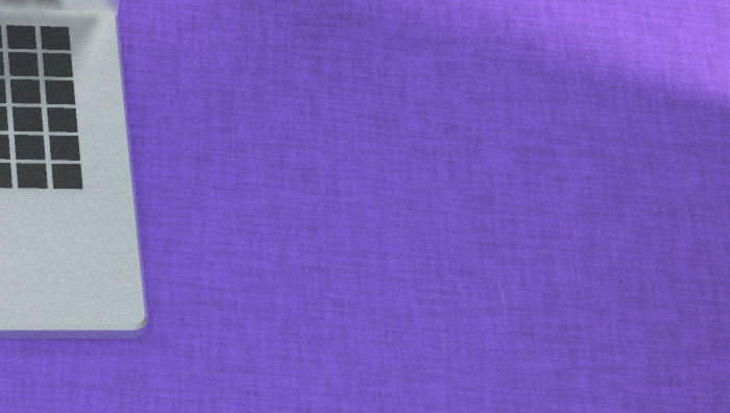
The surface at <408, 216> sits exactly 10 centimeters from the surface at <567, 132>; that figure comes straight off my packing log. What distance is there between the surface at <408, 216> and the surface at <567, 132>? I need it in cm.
I get 10 centimeters.
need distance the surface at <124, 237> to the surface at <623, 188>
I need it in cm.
25 centimeters
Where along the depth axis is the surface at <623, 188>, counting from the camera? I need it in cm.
Depth: 127 centimeters.
